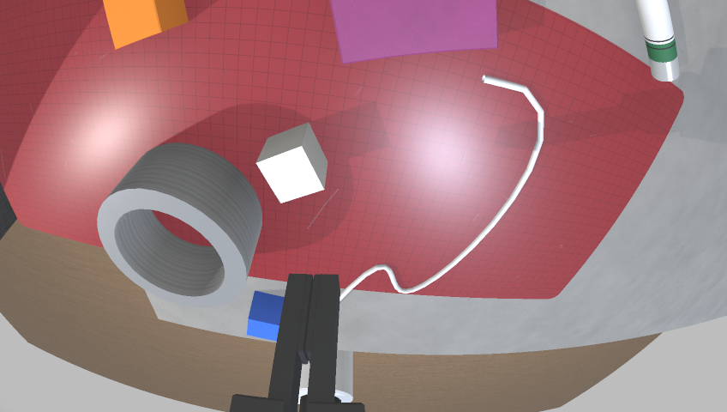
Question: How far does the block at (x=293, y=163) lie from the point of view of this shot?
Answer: 6.3 in

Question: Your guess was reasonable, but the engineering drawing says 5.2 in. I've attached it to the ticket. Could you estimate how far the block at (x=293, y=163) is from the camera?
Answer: 5.2 in

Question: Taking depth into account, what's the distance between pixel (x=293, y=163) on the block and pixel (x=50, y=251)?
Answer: 86.8 in

